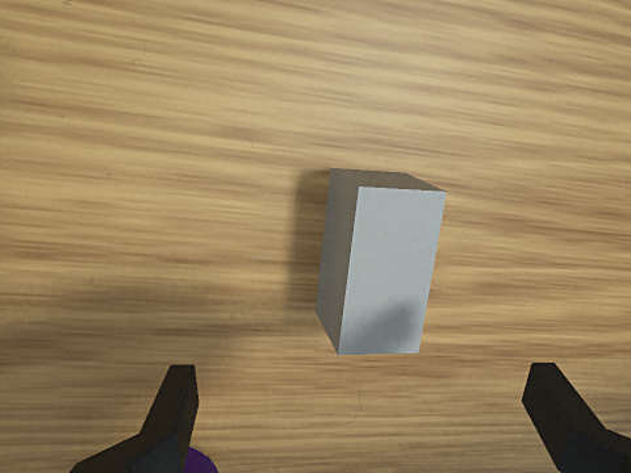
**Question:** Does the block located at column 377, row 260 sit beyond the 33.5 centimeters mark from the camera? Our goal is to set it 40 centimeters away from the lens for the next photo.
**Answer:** no

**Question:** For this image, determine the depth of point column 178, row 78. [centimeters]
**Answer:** approx. 17.8 centimeters

